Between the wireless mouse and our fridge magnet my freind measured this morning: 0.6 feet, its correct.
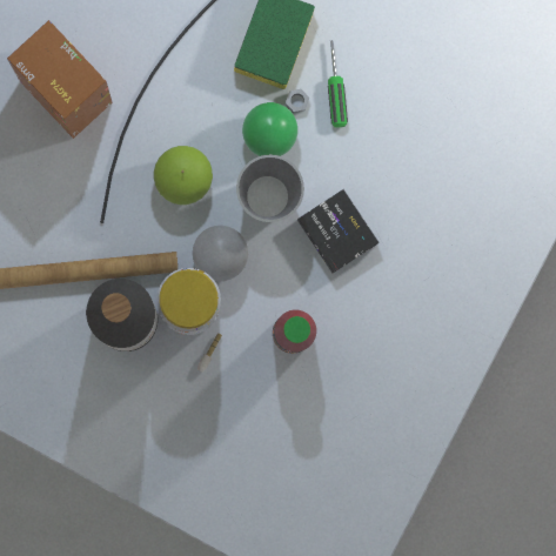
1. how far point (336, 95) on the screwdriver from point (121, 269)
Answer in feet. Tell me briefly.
Estimated: 1.1 feet.
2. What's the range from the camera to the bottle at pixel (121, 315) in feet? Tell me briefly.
Roughly 6.8 feet from the viewpoint.
